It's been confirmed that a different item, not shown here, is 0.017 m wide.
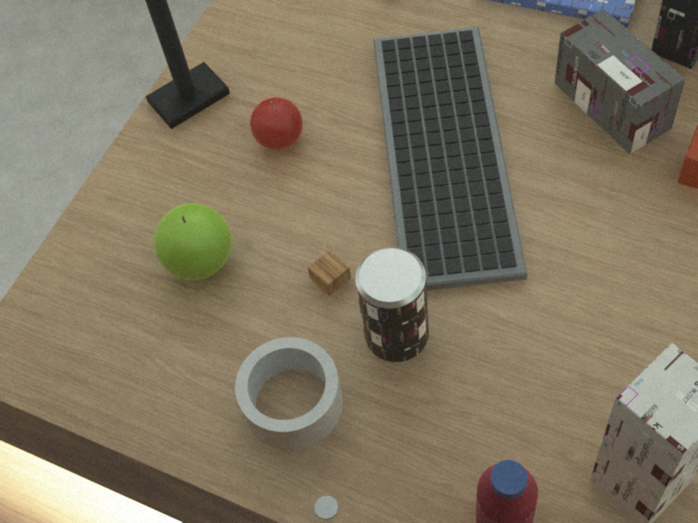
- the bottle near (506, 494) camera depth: 0.843 m.
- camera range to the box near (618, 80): 1.098 m.
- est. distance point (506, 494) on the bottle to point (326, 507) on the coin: 0.199 m.
